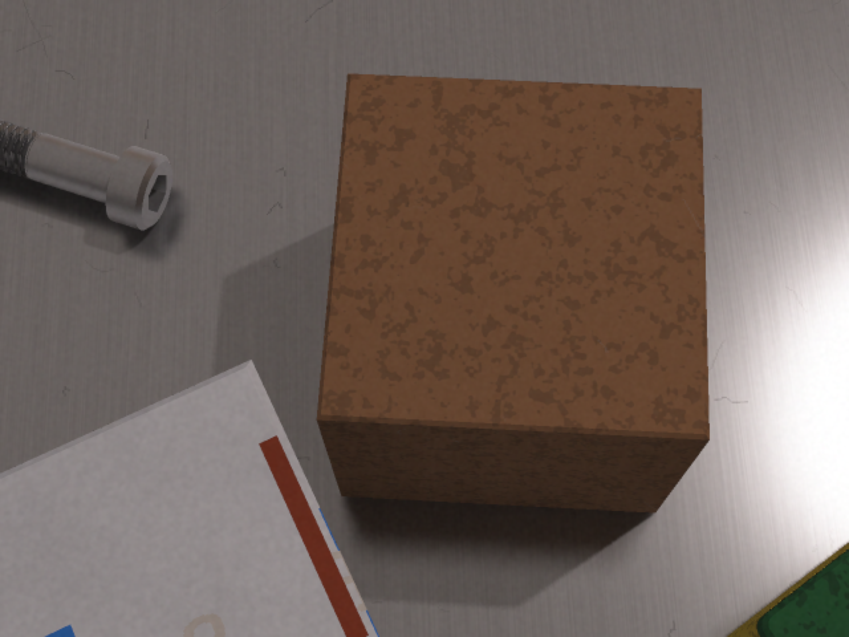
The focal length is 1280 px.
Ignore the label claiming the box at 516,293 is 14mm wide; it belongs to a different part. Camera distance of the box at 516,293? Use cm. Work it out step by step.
Physical size ≈ 6.9 cm
Opposite edges: (329, 285), (705, 301)
Apparent size = √((705 - 329)² + (301 - 285)²) = 376 px
Distance = focal length × physical size / apparent size = 1280 × 6.9 / 376 = 23.5 cm
